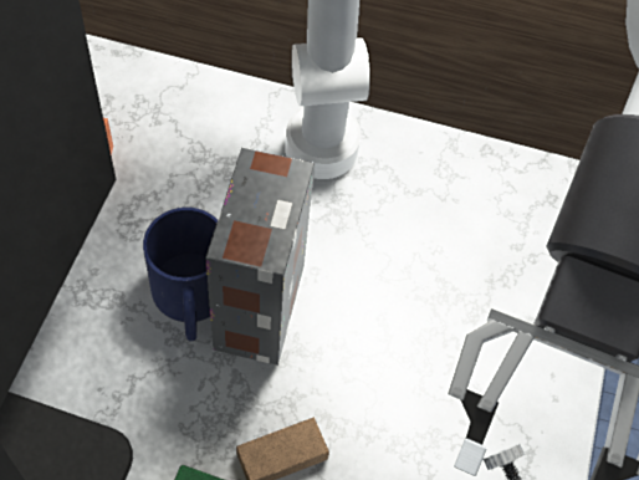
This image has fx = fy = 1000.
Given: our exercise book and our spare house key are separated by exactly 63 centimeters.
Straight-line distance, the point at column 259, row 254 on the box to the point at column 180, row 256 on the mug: 20.8 centimeters.
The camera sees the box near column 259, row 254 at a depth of 76.2 centimeters.
